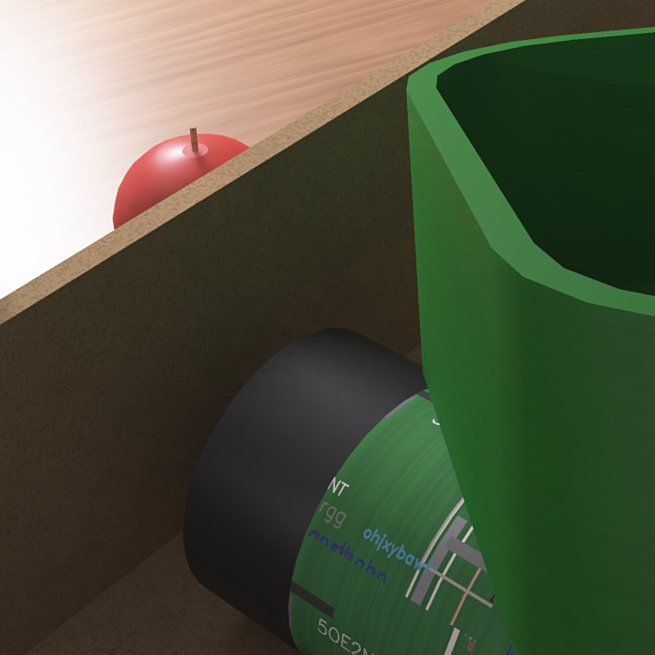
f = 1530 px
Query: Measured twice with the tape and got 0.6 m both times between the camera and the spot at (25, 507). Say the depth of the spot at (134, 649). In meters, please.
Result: 0.639
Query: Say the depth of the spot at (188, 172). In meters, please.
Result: 0.777
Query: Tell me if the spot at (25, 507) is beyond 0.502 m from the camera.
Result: Yes.
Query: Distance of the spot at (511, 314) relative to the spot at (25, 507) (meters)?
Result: 0.288
